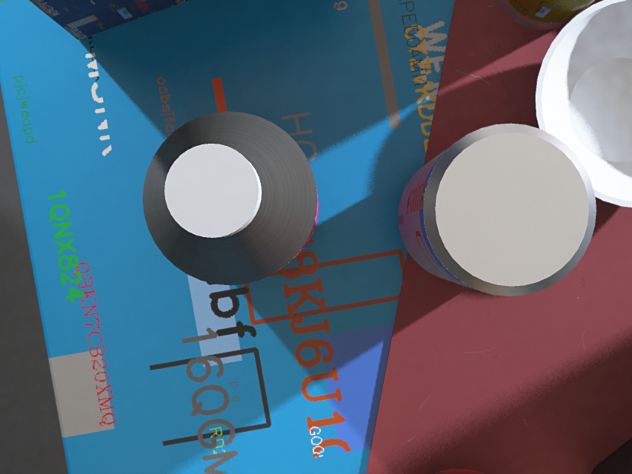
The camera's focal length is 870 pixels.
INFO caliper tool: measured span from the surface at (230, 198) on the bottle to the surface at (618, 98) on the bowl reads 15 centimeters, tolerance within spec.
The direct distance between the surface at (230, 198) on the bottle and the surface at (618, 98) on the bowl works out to 15 centimeters.
